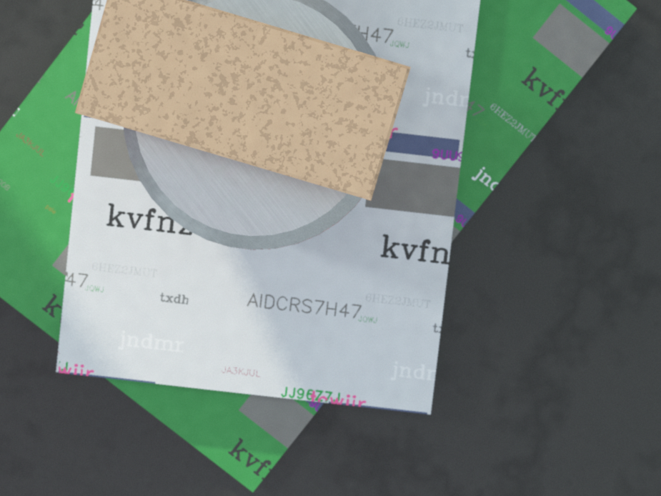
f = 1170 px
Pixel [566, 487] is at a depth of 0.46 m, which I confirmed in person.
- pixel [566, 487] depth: 0.46 m
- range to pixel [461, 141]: 0.428 m
